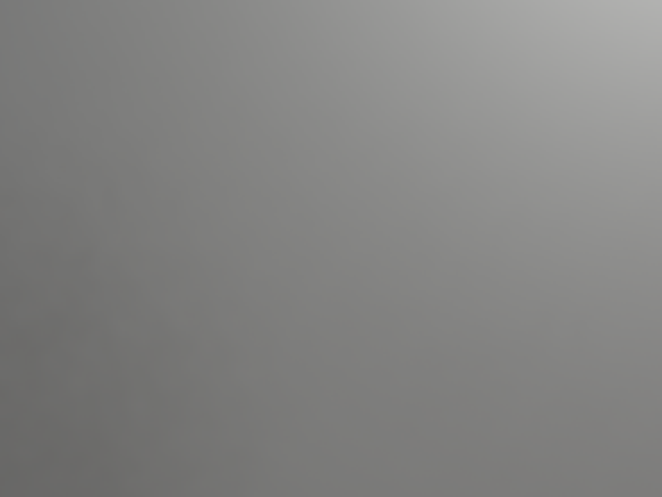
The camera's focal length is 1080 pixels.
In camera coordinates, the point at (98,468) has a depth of 8.5 inches.
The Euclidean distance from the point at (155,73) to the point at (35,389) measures 2.6 inches.
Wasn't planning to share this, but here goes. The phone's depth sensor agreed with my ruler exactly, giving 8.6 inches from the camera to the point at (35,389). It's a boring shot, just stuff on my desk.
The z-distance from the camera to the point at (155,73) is 7.9 inches.
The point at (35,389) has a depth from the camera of 8.6 inches.
